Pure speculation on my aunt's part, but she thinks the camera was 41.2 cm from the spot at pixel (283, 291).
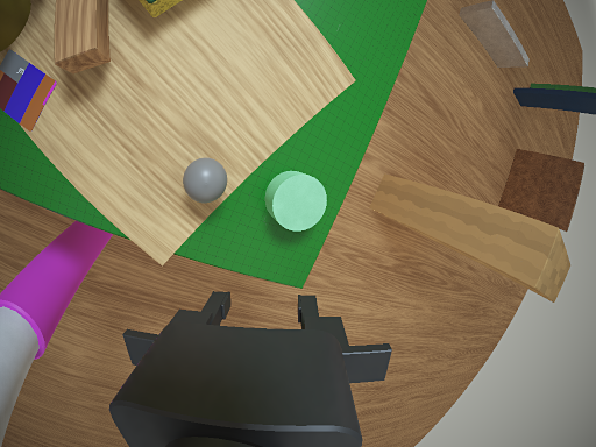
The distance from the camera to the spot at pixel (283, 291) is 132.2 cm.
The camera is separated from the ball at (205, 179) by 21.3 cm.
